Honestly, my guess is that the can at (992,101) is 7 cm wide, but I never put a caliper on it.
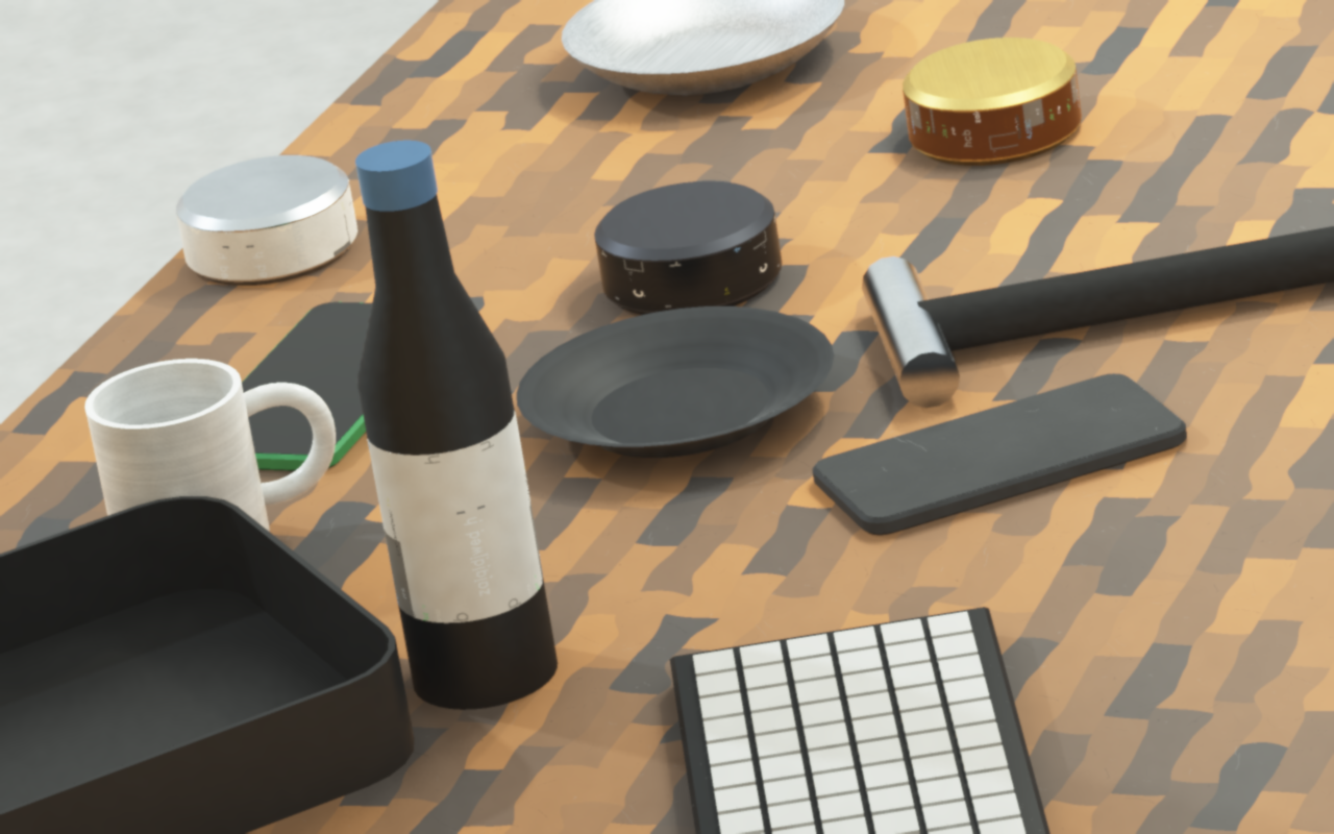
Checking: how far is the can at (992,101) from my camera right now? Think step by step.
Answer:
Physical size ≈ 8.4 cm
Opposite edges: (906, 112), (1078, 91)
Size in the image = sqrt((1078 - 906)^2 + (112 - 91)^2) = 173 px
Focal length ≈ 5440 px
Distance from the camera = focal length * physical size / size in the image = 5440 * 8.4 / 173 = 264.1 cm
